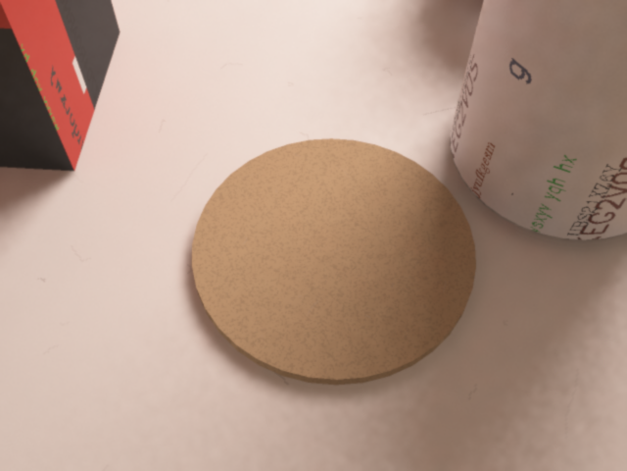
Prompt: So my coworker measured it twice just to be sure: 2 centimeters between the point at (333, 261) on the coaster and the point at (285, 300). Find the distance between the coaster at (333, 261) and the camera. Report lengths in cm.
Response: around 21.2 centimeters

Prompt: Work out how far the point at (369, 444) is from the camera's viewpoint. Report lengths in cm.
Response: around 18.5 centimeters

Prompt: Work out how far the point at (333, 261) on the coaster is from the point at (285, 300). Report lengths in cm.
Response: 2 centimeters

